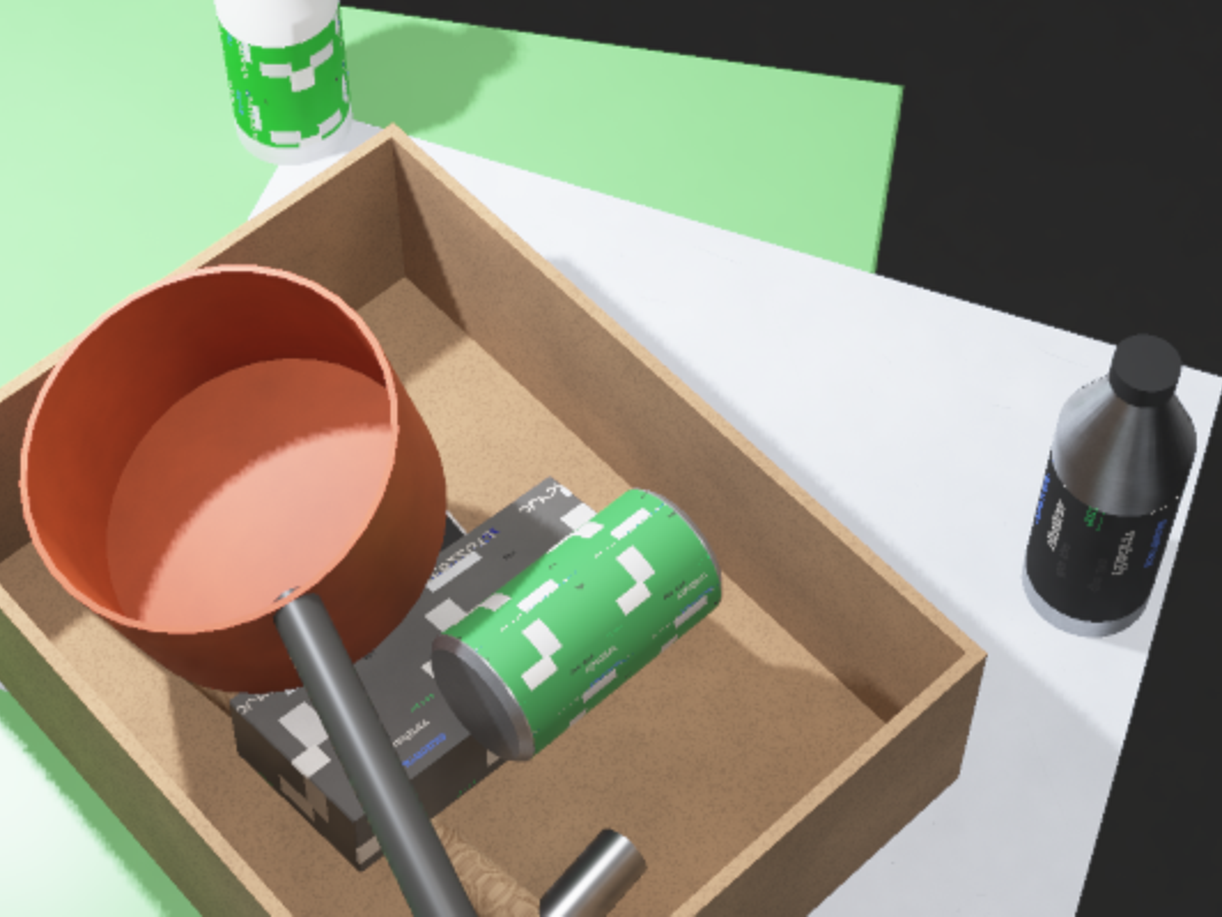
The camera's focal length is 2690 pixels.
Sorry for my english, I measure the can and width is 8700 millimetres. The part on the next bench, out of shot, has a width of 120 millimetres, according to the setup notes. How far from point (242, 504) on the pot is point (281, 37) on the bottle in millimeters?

~268 millimetres

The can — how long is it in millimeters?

~134 millimetres

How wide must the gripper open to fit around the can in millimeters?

I think there's been a mix-up: it looks like 64 millimetres, not 8700 millimetres.

